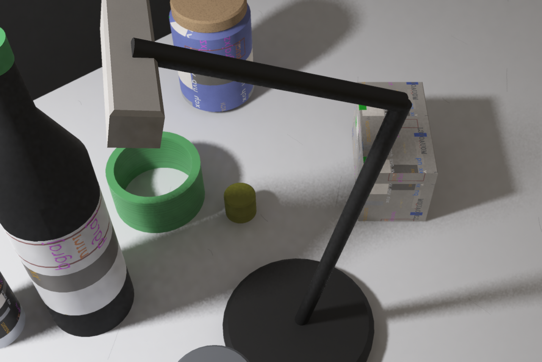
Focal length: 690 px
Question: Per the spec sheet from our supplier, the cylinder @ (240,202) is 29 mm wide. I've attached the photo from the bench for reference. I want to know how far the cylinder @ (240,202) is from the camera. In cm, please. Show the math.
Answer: True size ≈ 2.9 cm (your figure)
Opposite edges: (224, 203), (255, 202)
Apparent size = √((255 − 224)² + (203 − 202)²) = 31 px
Distance = focal length × true size / apparent size = 690 × 2.9 / 31 = 64.5 cm
